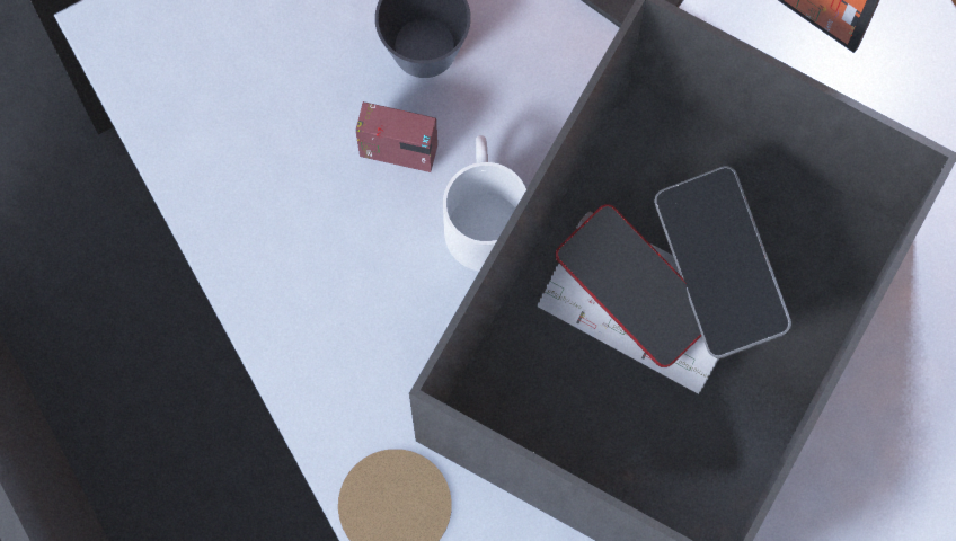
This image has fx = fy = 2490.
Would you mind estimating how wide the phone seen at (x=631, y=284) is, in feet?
approximately 0.2 feet
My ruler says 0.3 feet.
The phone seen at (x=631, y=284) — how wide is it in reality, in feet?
0.3 feet
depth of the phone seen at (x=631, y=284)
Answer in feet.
approximately 9.7 feet
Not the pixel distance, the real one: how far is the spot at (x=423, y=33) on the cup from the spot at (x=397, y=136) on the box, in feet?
approximately 0.7 feet
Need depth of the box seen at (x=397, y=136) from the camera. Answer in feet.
approximately 9.8 feet
